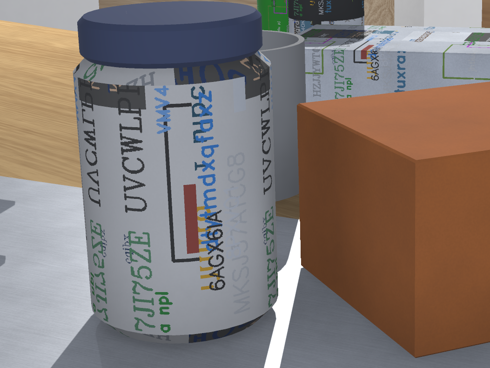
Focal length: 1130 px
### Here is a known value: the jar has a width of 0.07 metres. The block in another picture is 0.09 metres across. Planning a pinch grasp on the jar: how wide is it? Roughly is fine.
0.07 metres

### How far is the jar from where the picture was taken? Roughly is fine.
0.39 metres.

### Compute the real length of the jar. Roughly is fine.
0.13 metres.

